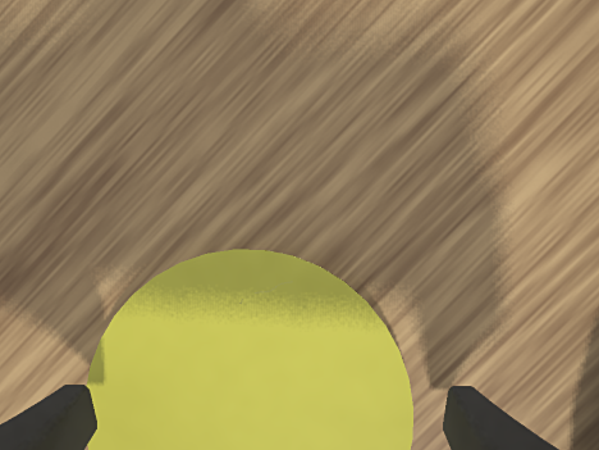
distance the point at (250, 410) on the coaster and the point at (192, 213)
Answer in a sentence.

Taking depth into account, the point at (250, 410) on the coaster and the point at (192, 213) are 62 millimeters apart.

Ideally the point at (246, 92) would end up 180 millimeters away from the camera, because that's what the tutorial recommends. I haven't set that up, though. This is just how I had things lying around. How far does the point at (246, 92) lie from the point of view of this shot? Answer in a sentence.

The camera is separated from the point at (246, 92) by 128 millimeters.

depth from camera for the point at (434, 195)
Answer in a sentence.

Measured from the camera, the point at (434, 195) is 122 millimeters away.

